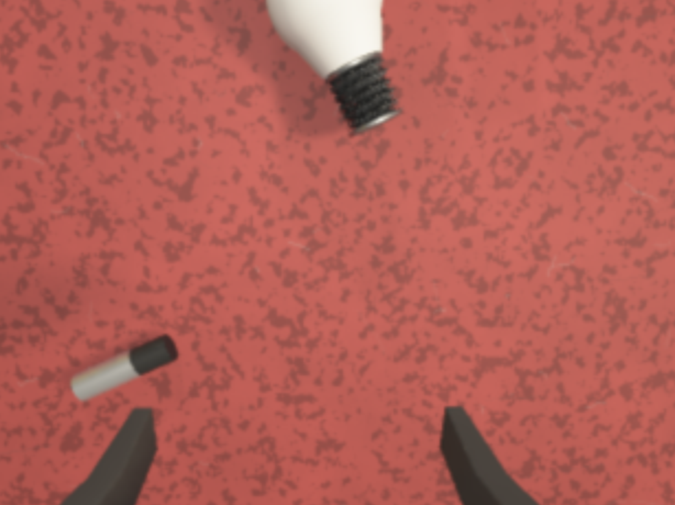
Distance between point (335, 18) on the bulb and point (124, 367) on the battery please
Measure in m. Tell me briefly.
Just about 0.178 m.
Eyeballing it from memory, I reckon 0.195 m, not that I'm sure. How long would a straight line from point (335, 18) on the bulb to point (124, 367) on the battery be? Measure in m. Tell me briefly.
My estimate is 0.178 m.
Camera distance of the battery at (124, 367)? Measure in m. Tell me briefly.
I'd estimate 0.208 m.
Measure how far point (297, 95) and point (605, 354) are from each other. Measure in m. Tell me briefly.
0.207 m or so.
